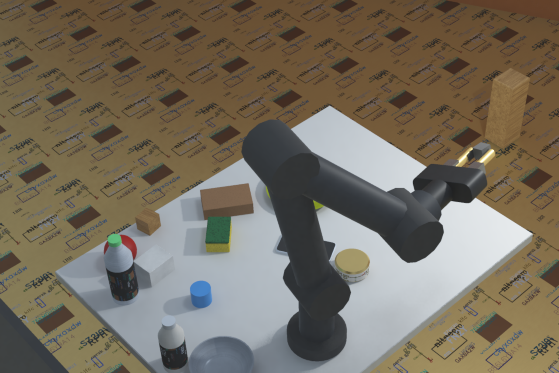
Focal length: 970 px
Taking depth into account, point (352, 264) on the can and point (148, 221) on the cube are 0.5m apart.
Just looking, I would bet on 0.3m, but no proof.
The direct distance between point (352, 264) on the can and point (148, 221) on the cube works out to 0.5m.
